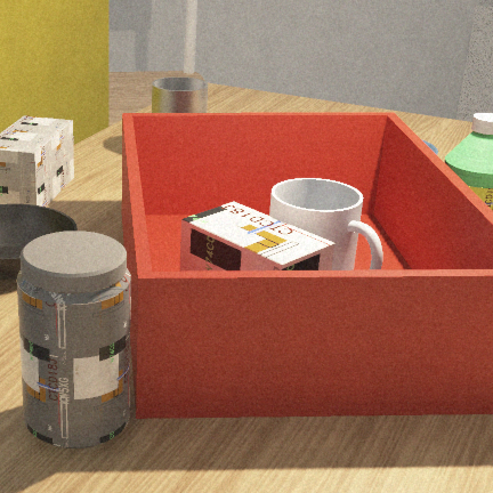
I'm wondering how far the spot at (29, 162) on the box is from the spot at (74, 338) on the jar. 445mm
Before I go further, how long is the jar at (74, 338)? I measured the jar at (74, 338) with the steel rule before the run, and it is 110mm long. 110mm
